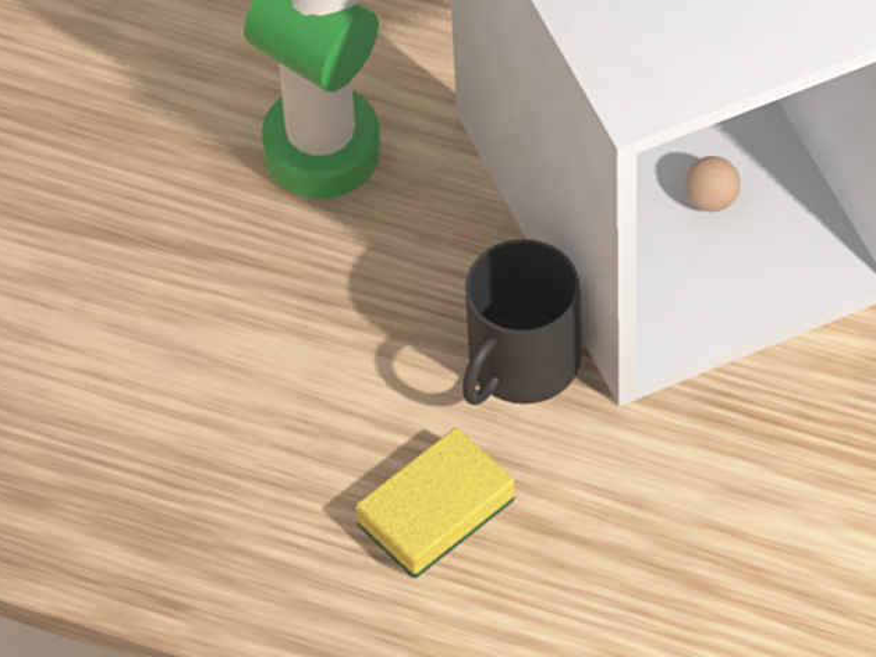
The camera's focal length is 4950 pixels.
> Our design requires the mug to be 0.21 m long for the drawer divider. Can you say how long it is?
0.12 m
